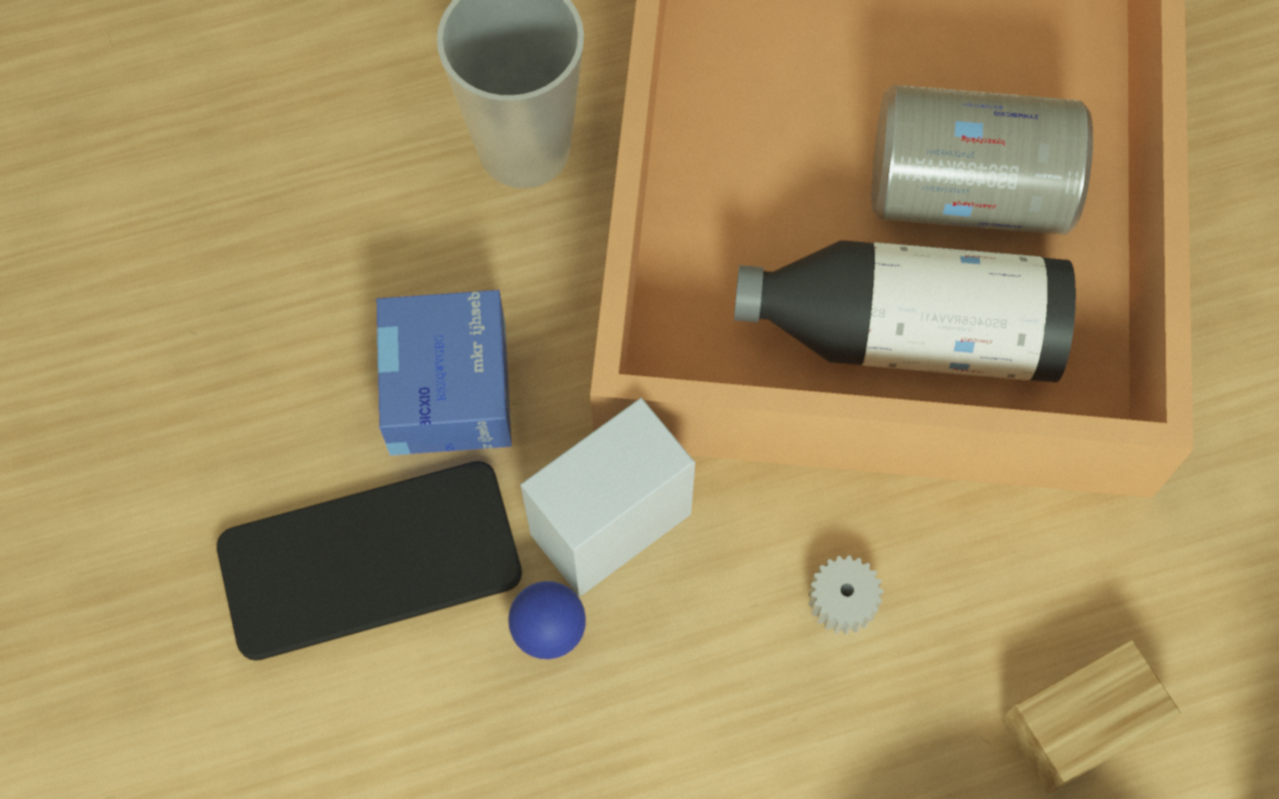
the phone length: 0.15 metres
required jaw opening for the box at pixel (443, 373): 0.07 metres
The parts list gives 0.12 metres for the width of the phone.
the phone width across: 0.12 metres
